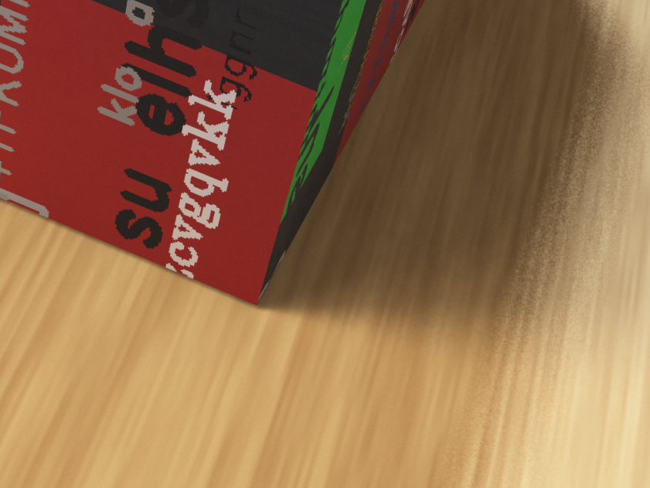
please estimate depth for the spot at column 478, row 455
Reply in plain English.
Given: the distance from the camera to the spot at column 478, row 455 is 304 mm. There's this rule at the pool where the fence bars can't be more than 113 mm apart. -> The depth is 304 mm.
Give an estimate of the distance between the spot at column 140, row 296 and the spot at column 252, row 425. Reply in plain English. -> Straight line: 37 mm.
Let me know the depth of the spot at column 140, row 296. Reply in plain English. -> It's 313 mm away.
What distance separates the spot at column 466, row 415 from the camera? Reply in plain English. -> 310 mm.
